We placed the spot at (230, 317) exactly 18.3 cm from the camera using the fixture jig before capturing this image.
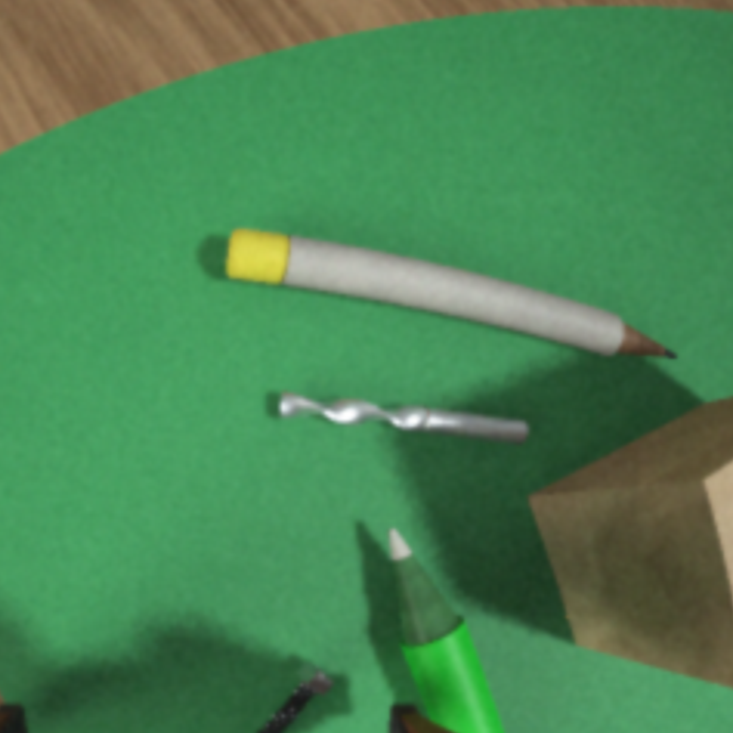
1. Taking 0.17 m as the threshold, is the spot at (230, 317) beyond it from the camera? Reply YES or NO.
YES
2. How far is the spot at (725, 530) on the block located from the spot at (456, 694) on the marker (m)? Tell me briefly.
0.084 m
